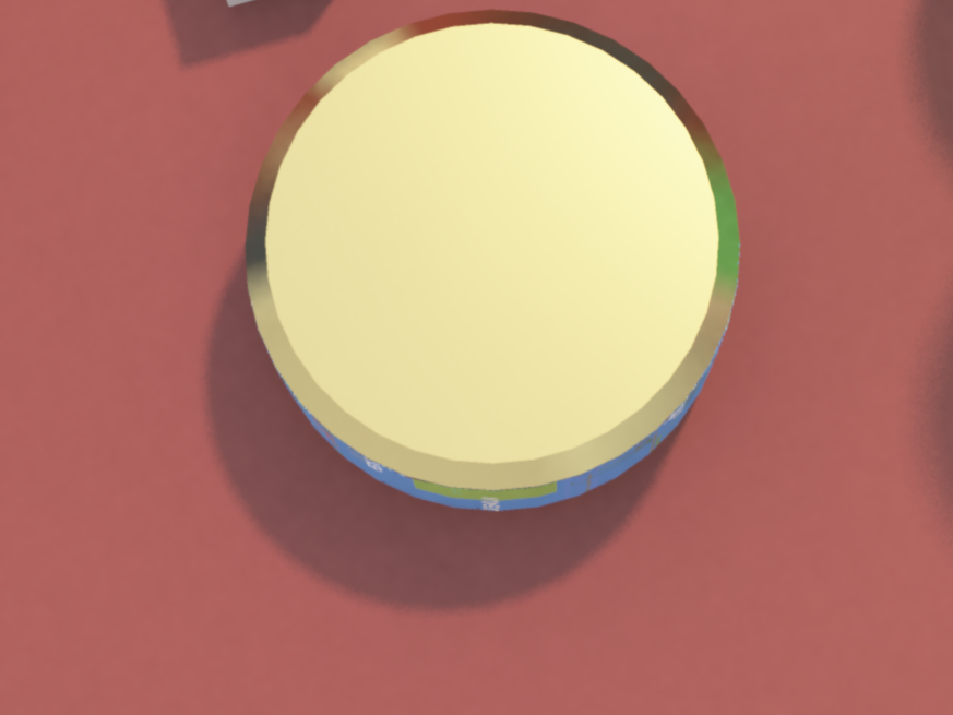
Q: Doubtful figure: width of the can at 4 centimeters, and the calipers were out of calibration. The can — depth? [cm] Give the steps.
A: Real size ~ 8.4 cm
Edges: (276, 367), (715, 148)
Size in the image = sqrt((715 - 276)**2 + (367 - 148)**2) = 491 px
Focal length ~ 2350 px
Distance = focal length * real size / size in the image = 2350 * 8.4 / 491 = 40.2 cm
